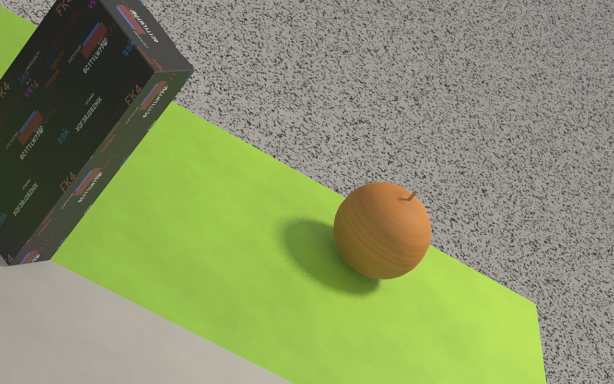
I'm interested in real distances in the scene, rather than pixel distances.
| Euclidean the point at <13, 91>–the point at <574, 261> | 7 feet |
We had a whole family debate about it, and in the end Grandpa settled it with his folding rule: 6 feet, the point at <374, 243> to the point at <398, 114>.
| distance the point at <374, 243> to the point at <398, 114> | 6 feet |
